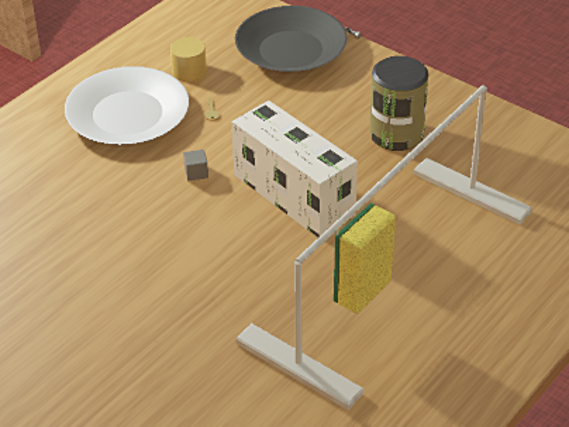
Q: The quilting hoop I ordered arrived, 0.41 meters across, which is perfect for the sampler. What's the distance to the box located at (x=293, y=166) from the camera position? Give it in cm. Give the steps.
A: Physical span ≈ 18.5 cm
Opposite edges: (233, 121), (349, 208)
Span in the image = √((349 - 233)² + (208 - 121)²) = 145 px
Focal length ≈ 1310 px
Distance = focal length × physical span / span in the image = 1310 × 18.5 / 145 = 167.1 cm
